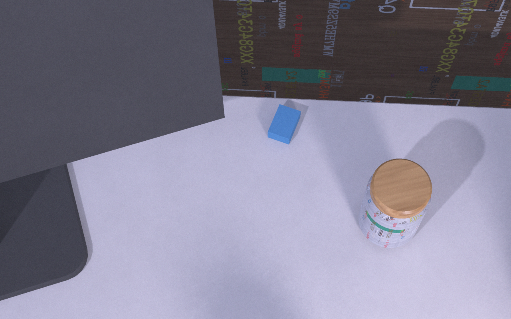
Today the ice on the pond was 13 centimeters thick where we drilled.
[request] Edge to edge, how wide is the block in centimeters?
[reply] 2.6 centimeters
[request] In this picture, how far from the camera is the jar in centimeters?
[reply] 71.7 centimeters
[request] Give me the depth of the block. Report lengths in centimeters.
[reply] 84.5 centimeters
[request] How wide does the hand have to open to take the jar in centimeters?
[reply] 5.8 centimeters
